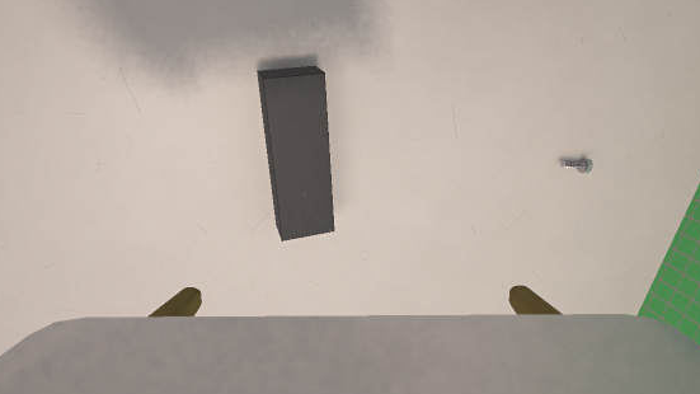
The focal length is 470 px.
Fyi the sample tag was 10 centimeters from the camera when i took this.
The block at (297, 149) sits 27.4 centimeters from the camera.
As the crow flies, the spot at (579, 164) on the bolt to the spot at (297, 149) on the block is 22.8 centimeters.
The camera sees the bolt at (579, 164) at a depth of 36.4 centimeters.
